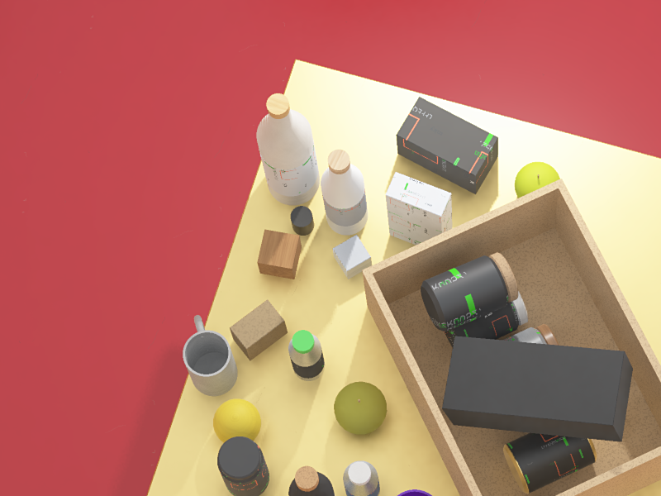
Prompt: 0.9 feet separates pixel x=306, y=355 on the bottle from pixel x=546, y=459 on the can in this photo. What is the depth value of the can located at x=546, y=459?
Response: 8.6 feet

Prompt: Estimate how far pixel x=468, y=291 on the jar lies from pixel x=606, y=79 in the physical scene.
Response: 2.6 feet

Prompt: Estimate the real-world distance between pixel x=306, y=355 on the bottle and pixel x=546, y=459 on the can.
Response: 0.9 feet

